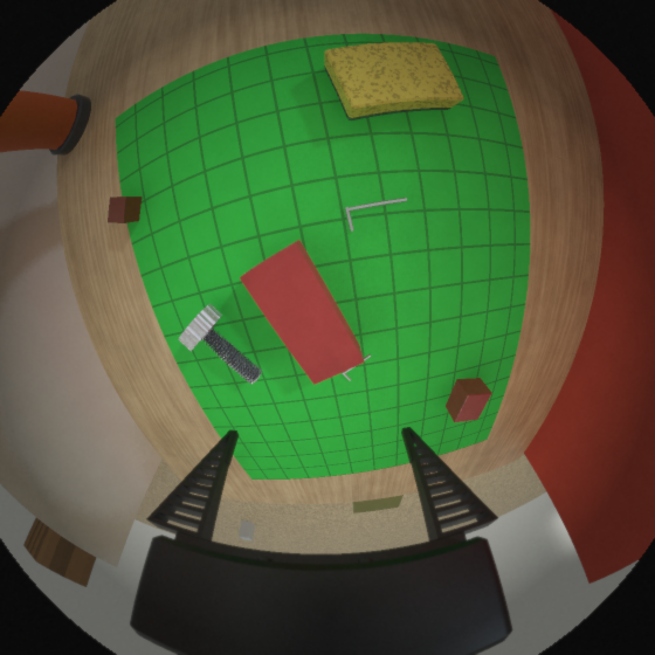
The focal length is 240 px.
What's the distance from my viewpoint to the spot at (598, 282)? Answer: Estimated at 0.231 metres.
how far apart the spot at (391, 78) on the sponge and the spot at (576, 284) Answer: I get 0.366 metres.
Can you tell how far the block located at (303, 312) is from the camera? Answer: Somewhere near 0.199 metres.
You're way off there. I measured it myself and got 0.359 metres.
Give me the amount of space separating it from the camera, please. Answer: That's 0.359 metres.
